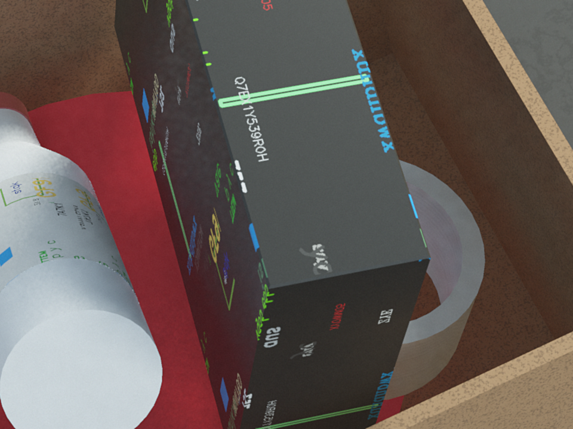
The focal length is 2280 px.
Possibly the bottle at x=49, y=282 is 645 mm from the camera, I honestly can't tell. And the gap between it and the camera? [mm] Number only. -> 840
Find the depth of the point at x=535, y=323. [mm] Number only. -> 1083
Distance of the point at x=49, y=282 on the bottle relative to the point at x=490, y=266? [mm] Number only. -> 321
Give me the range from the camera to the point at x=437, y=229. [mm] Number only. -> 985
